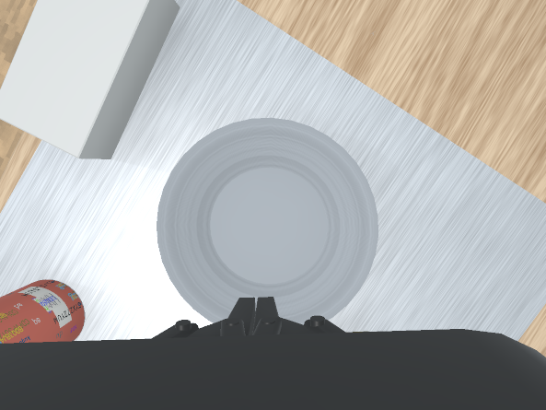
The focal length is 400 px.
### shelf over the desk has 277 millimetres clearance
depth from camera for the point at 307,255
287 millimetres

